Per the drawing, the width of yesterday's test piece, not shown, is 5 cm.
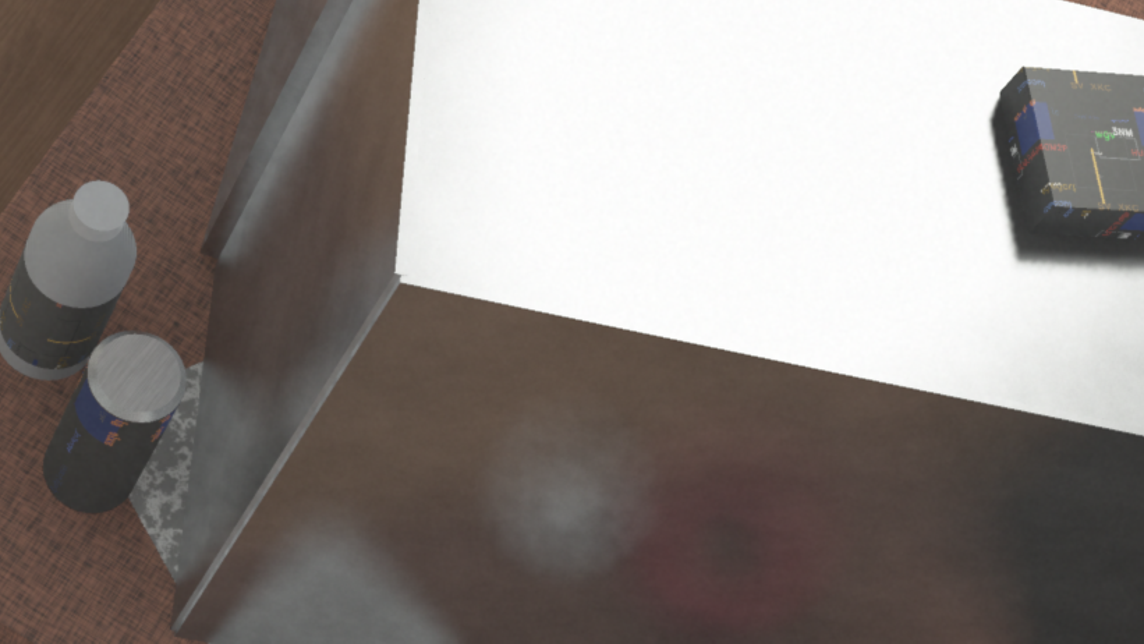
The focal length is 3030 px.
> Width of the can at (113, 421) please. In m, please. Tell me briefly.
The can at (113, 421) has a width of 0.05 metres.
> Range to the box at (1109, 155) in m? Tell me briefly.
Measured from the camera, the box at (1109, 155) is 1.44 metres away.
